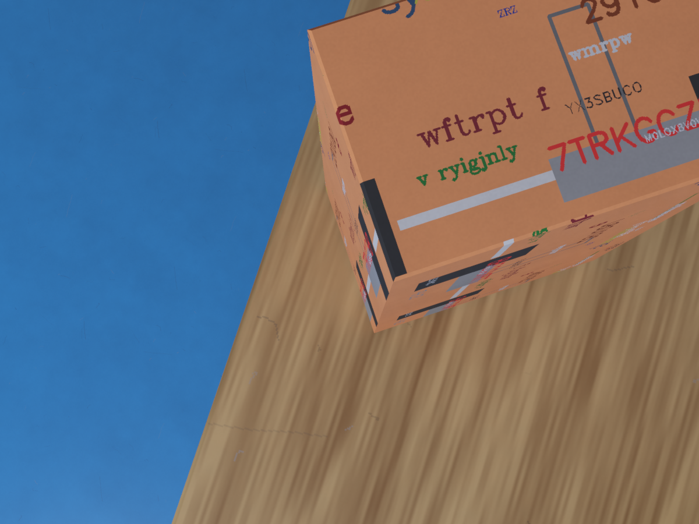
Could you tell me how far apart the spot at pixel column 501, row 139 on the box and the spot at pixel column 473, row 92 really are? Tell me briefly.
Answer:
Roughly 12 mm.
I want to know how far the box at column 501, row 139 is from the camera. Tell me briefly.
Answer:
Maybe 207 mm.
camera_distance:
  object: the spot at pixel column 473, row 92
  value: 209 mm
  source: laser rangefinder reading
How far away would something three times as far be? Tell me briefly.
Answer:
That would be 627 mm.
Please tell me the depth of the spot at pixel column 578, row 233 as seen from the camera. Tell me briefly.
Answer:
That's 234 mm.
